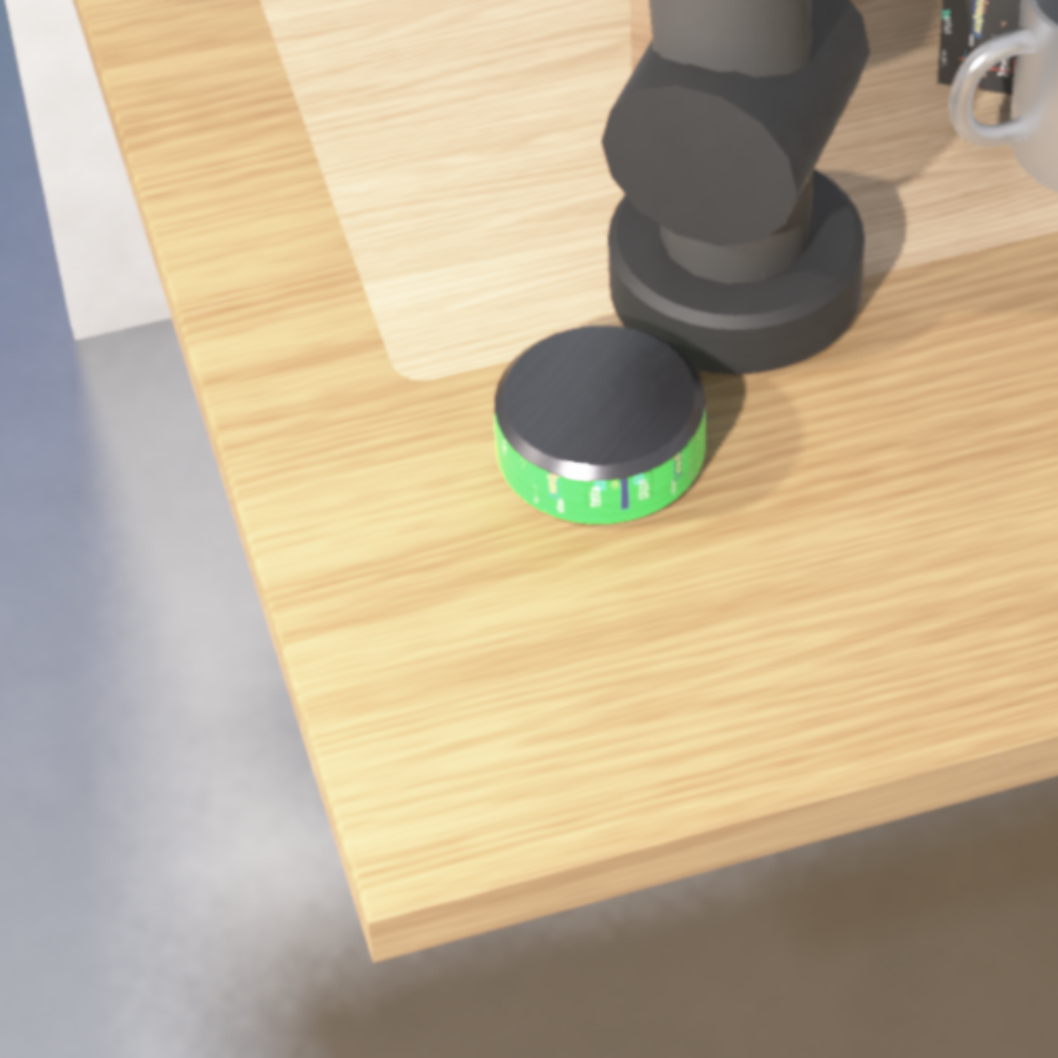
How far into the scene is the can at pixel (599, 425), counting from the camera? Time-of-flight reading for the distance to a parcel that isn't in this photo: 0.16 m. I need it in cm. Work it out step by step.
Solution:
True span ≈ 8.3 cm
Edges: (494, 425), (704, 425)
Span in pixels = 704 − 494 = 210 px
Focal length ≈ 3330 px
Distance from the camera = focal length × true span / span in pixels = 3330 × 8.3 / 210 = 131.6 cm
